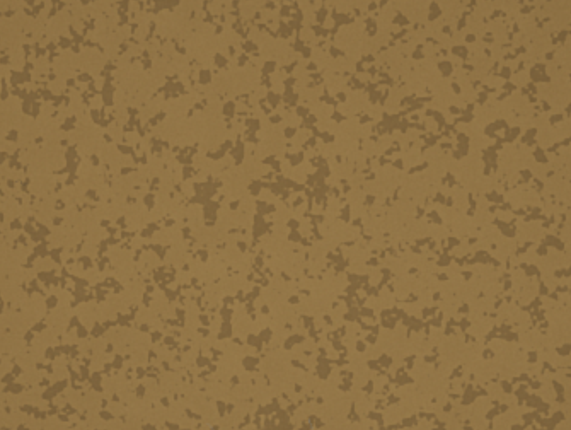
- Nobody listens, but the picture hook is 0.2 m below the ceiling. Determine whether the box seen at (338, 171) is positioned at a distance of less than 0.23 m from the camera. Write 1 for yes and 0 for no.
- 1
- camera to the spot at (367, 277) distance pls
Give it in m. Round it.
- 0.19 m
